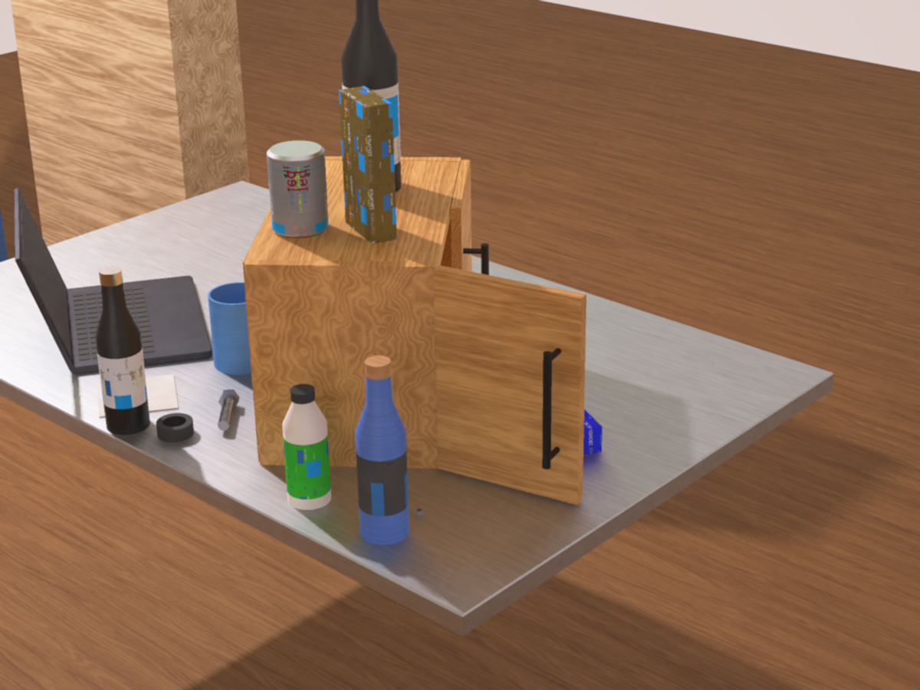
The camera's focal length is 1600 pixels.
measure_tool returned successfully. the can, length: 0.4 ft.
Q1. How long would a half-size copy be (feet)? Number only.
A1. 0.2

